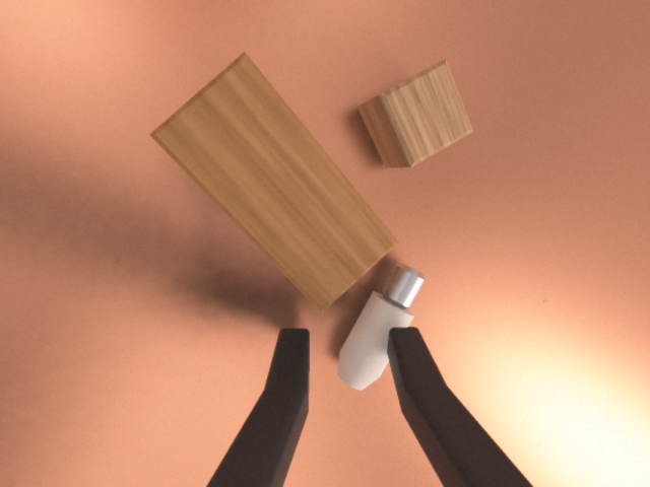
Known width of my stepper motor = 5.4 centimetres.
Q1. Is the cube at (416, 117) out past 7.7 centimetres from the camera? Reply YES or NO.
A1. YES

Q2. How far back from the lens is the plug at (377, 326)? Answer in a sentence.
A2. I'd say 12.2 centimetres.

